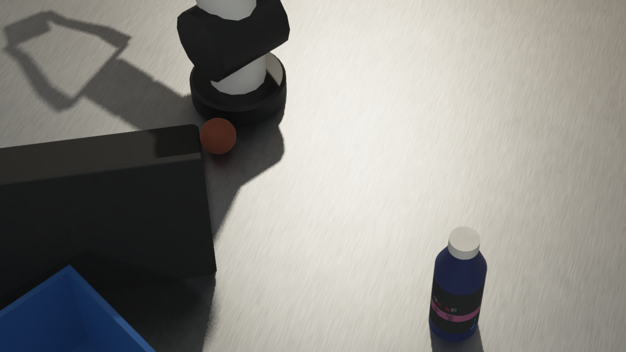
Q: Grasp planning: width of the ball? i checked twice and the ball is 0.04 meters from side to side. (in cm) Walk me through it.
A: Actual span ≈ 4.0 cm, as given
There's nothing to calculate: the width is 4.0 cm.
